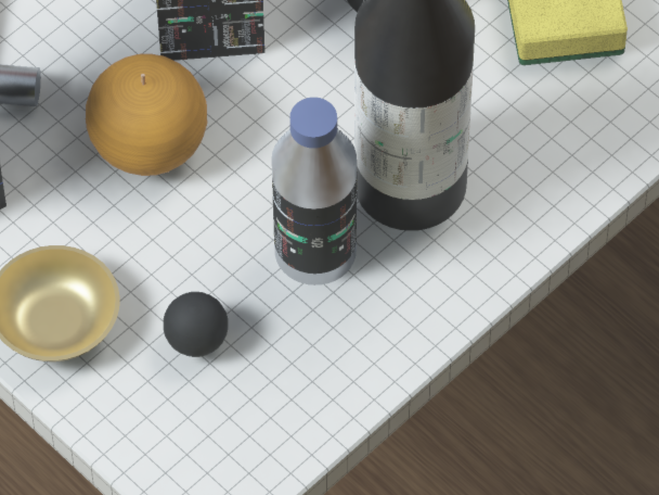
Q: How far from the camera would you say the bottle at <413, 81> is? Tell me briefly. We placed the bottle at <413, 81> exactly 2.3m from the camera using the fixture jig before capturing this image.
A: Based on your figure, 2.3m.
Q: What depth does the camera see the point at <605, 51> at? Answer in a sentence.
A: That's 2.52m.
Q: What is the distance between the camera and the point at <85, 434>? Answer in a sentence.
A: It's 2.38m away.
